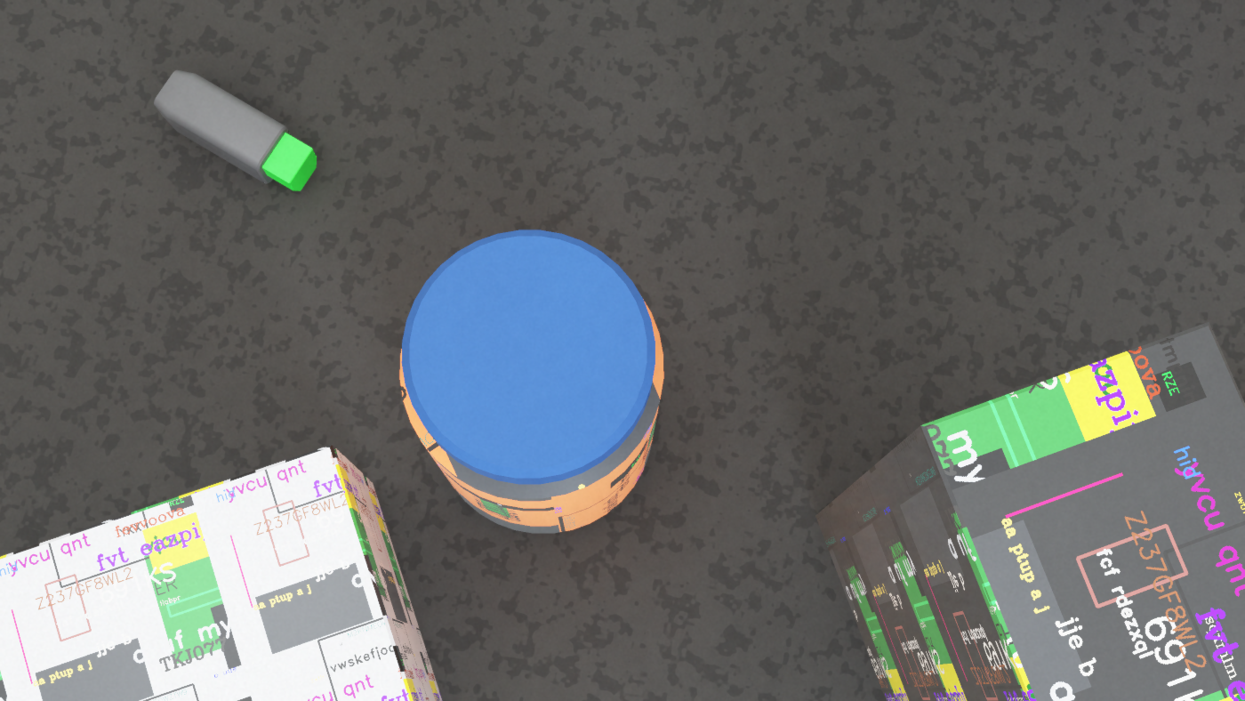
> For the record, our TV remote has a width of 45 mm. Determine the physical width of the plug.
18 mm
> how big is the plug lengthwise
51 mm
